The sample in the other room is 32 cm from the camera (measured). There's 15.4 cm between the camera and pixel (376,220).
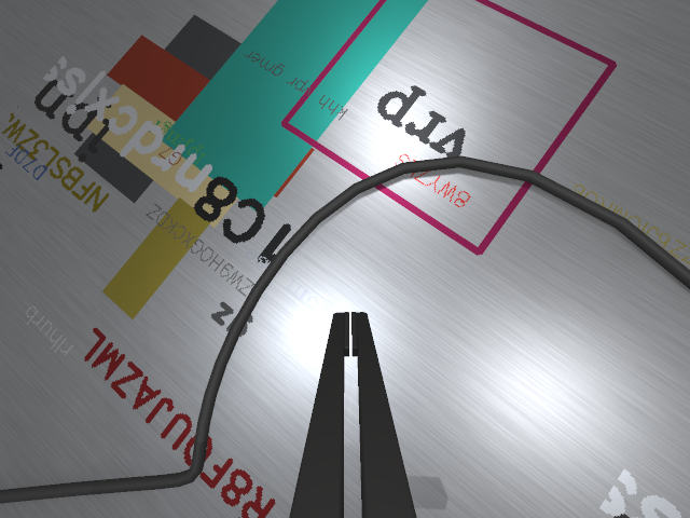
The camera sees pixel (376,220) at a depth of 15.4 cm.
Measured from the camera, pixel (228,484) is 14 cm away.
